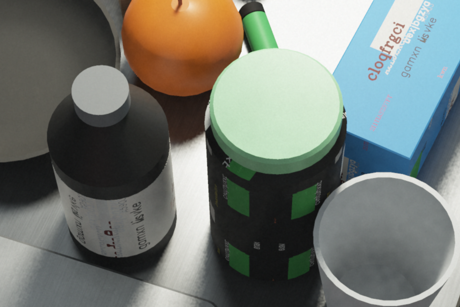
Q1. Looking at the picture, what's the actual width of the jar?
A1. 2.9 inches

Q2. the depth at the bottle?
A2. 31.6 inches

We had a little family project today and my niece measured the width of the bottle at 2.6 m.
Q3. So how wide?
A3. Roughly 2.6 inches. The 2.6 m figure must have the wrong number or unit.

